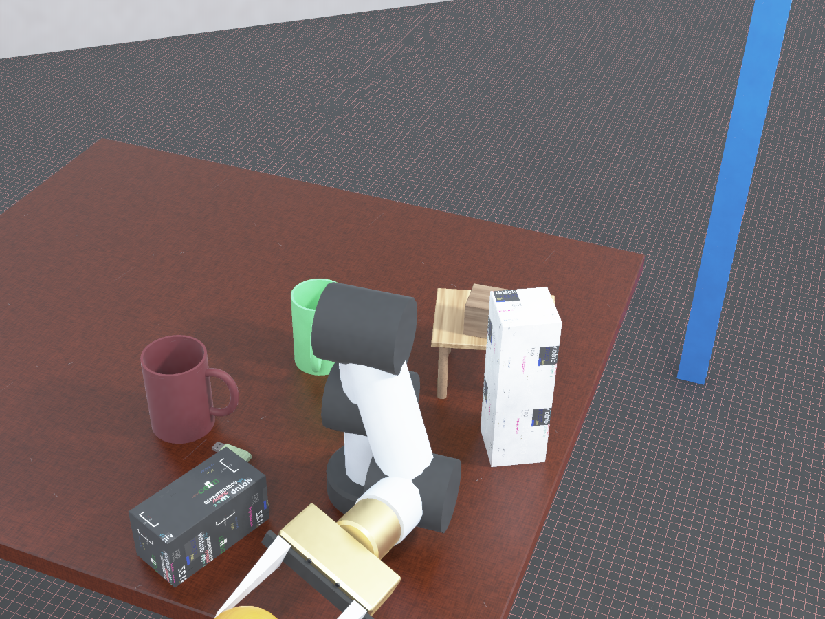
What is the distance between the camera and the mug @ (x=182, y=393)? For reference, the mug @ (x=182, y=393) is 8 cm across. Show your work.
True size = 8.0 cm (your figure)
Opposite edges: (146, 394), (233, 379)
Apparent size = √((233 - 146)² + (394 - 379)²) = 88 px
Focal length ≈ 1100 px
Distance = focal length · true size / apparent size = 1100 · 8.0 / 88 = 100.0 cm
